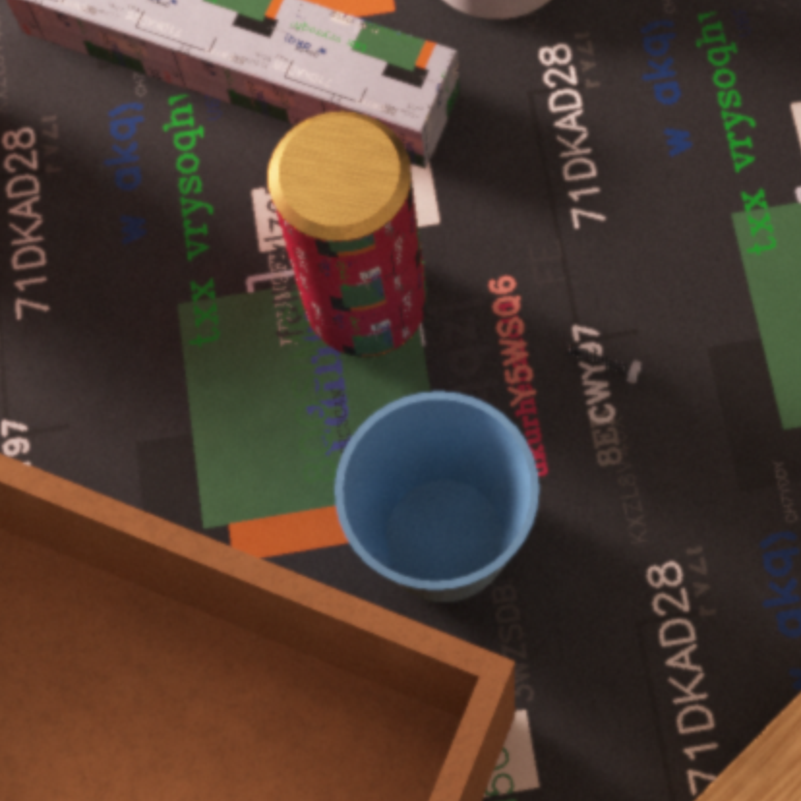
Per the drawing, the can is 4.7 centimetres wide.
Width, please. The answer is 4.7 centimetres.
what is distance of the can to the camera That's 63 centimetres.
